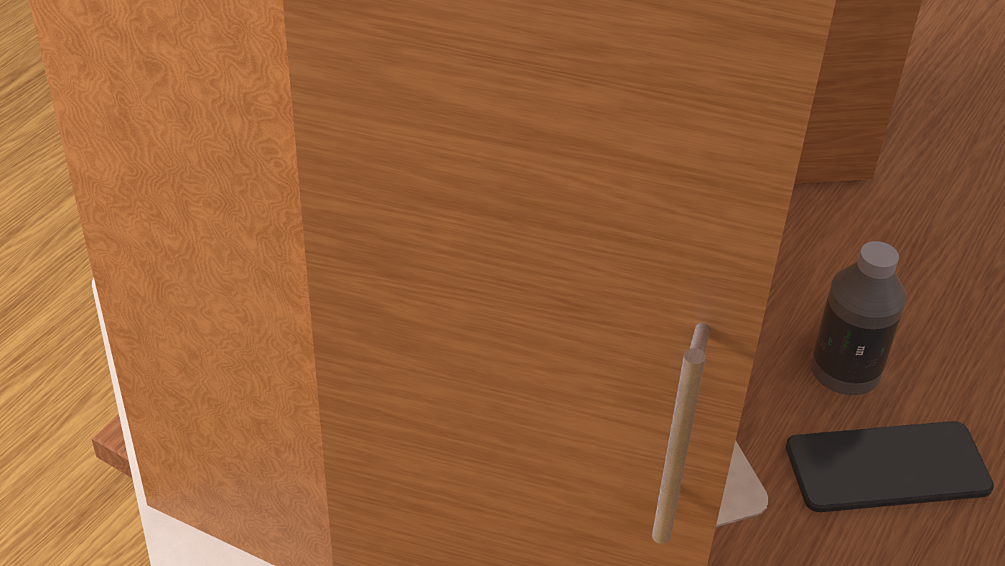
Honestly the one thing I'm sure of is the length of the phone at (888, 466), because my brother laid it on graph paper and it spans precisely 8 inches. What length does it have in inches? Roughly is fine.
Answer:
8 inches
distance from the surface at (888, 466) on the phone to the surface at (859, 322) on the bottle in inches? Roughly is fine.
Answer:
6 inches
